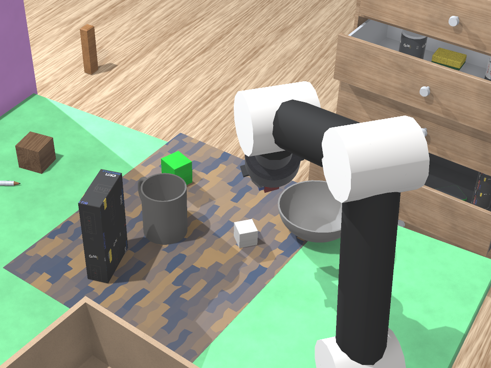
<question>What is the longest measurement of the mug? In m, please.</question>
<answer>0.13 m</answer>
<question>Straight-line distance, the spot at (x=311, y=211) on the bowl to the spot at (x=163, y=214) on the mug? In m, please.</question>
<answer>0.28 m</answer>
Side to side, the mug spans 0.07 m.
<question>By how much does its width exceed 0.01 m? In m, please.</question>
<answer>0.06 m</answer>
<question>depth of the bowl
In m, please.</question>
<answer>1.38 m</answer>
